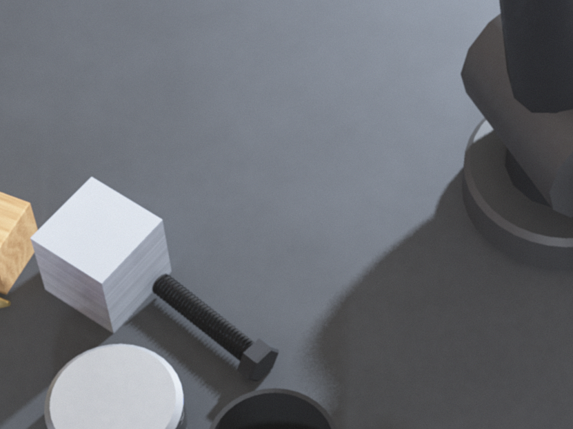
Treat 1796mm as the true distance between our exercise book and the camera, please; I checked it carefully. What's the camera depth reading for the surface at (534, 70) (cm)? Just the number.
98.8

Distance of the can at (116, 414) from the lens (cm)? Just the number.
102.2

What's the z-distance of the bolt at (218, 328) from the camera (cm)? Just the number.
107.3

